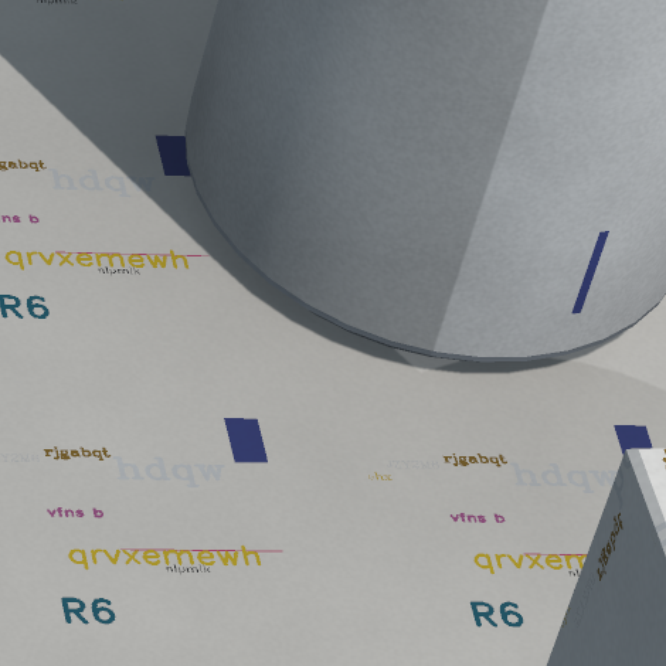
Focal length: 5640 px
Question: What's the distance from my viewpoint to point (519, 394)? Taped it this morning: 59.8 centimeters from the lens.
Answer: 59.8 centimeters

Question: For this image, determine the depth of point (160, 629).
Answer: 56.2 centimeters

